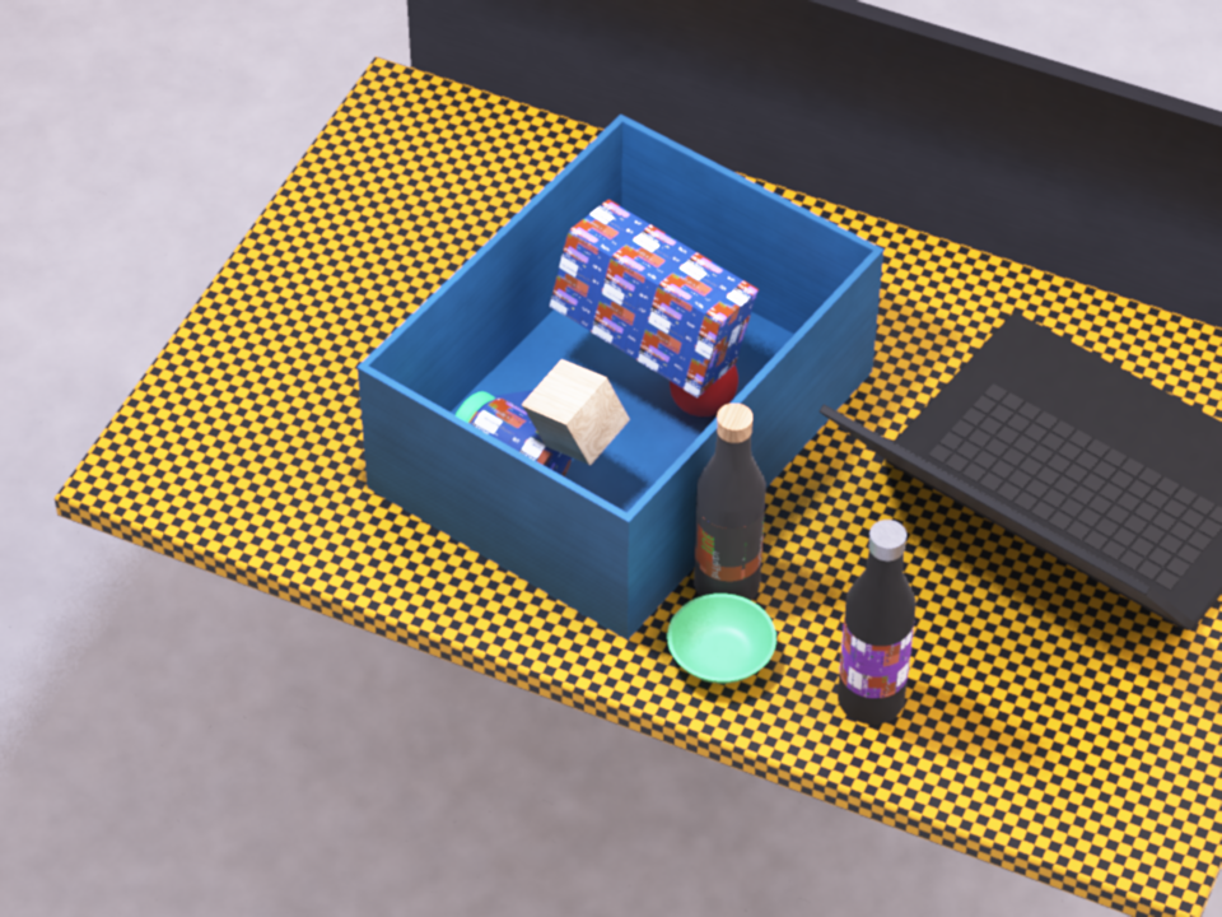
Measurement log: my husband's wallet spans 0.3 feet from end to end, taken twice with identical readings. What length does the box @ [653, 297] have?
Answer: about 0.6 feet
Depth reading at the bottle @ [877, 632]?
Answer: about 9.3 feet
